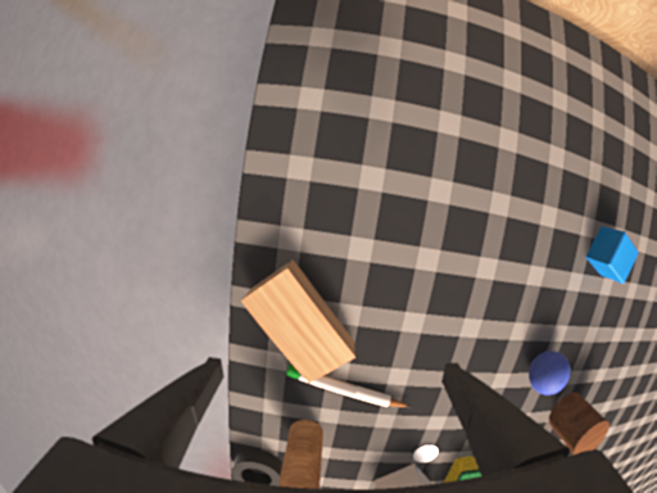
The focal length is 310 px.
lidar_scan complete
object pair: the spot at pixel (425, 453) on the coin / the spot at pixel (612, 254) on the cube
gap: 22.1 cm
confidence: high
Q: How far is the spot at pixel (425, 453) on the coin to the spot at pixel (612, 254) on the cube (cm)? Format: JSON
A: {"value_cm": 22.1}
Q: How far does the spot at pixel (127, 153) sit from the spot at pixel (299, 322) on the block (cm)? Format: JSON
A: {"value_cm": 97.5}
